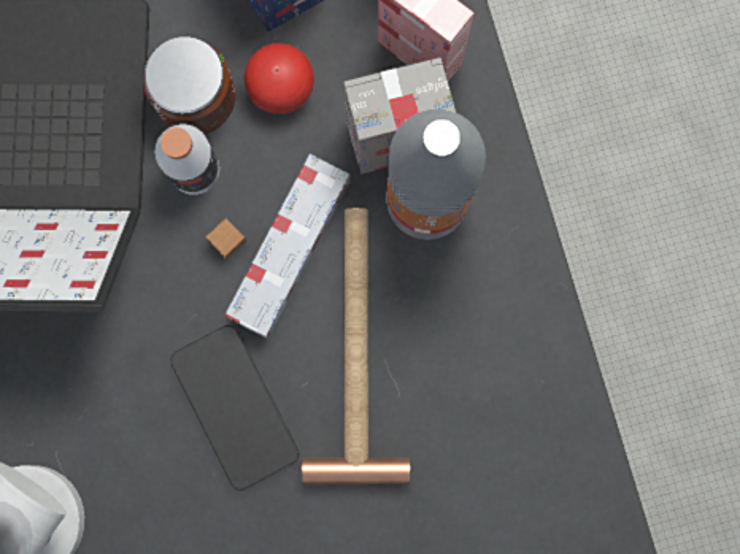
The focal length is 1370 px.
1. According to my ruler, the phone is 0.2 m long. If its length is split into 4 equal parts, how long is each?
0.05 m
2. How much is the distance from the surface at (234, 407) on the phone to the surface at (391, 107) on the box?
0.46 m
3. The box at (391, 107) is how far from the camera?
1.65 m
